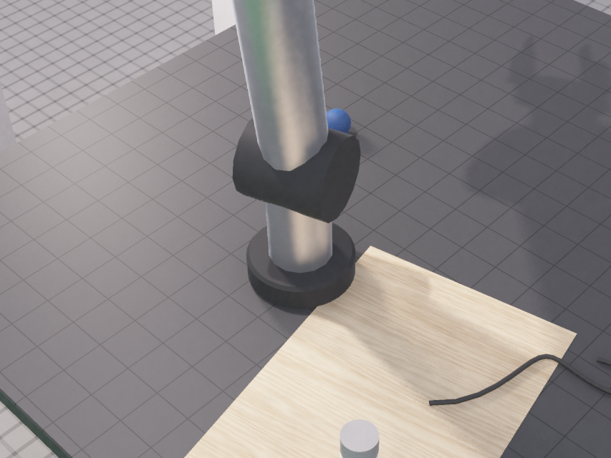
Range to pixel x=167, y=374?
The depth of pixel x=167, y=374 is 44.9 inches.
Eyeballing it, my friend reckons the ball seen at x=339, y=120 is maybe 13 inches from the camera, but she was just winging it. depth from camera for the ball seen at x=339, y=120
Relative to the camera, the ball seen at x=339, y=120 sits at a depth of 55.5 inches.
